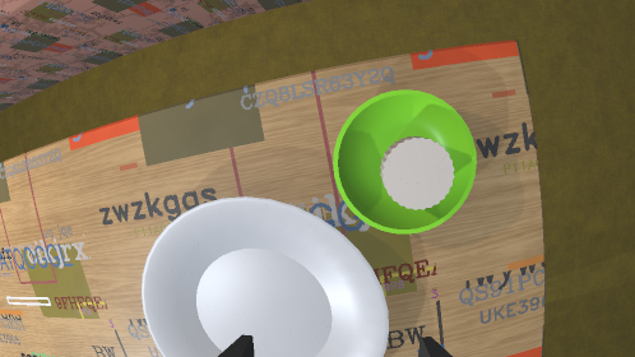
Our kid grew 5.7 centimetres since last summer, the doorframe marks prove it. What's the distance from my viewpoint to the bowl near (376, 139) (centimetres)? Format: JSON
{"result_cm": 24.2}
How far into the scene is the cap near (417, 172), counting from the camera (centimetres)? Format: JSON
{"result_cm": 21.5}
